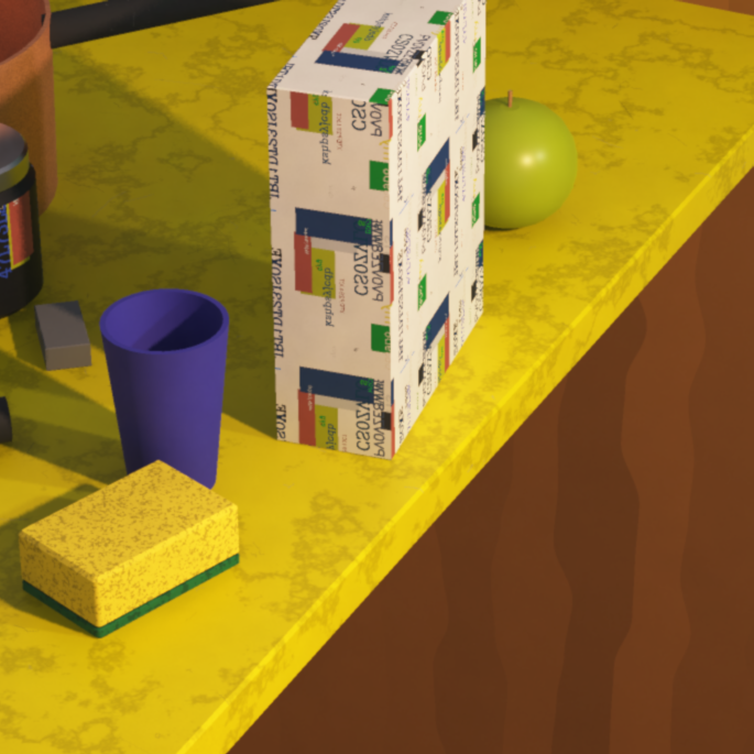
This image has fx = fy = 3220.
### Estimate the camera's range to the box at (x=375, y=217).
roughly 1.64 meters

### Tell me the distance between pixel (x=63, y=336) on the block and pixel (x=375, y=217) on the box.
roughly 0.24 meters

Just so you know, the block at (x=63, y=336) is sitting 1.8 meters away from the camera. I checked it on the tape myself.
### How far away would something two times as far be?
3.6 meters

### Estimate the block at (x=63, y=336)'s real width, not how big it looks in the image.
roughly 0.03 meters

